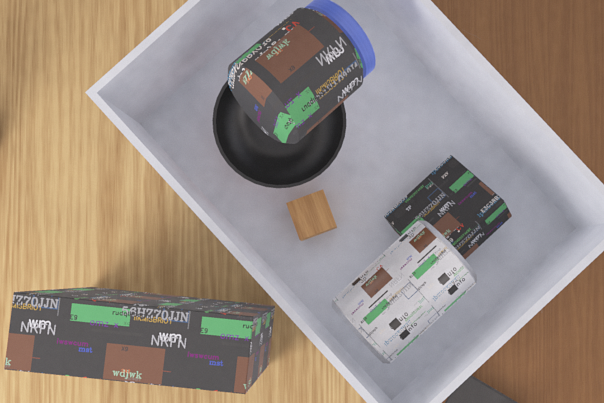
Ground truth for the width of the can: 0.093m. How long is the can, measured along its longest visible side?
0.141m.

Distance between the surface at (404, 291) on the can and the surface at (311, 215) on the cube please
It comes to 0.194m.

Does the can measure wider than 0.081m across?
Yes.

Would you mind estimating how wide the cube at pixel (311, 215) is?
0.048m wide.

